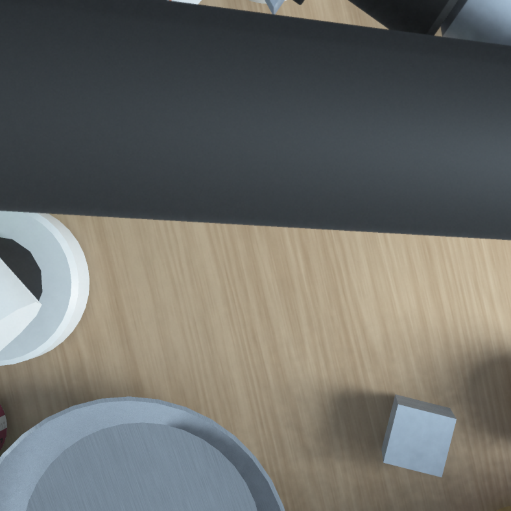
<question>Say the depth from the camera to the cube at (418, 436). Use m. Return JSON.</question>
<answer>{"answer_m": 0.644}</answer>
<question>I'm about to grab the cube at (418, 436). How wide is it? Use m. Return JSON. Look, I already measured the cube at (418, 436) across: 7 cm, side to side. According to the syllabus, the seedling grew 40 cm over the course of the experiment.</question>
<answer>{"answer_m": 0.07}</answer>
